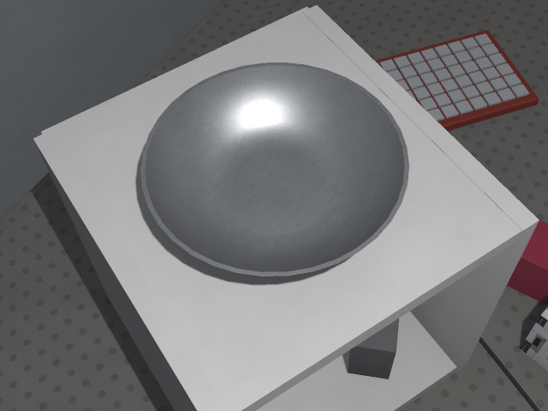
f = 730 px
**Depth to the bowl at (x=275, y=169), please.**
Around 52.8 centimetres

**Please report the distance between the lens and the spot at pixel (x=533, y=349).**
Around 70.6 centimetres

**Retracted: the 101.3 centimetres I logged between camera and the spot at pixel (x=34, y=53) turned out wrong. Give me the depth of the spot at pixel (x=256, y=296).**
Around 47.5 centimetres

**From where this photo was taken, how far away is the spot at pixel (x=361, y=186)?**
Around 50.8 centimetres

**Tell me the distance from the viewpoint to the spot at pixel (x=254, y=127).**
Around 54.4 centimetres

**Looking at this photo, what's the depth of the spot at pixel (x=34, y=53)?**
Around 98.4 centimetres

